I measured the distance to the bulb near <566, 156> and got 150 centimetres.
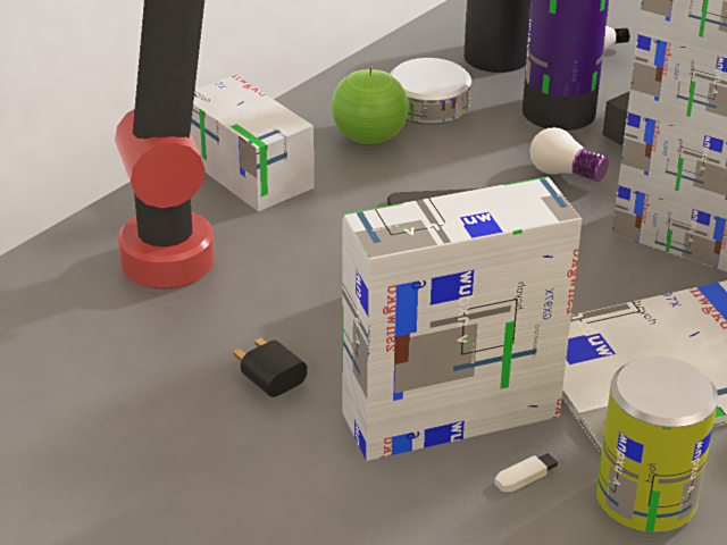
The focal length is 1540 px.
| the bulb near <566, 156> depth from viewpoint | 150 centimetres |
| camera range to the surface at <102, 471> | 118.4 centimetres |
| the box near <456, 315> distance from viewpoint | 113.9 centimetres |
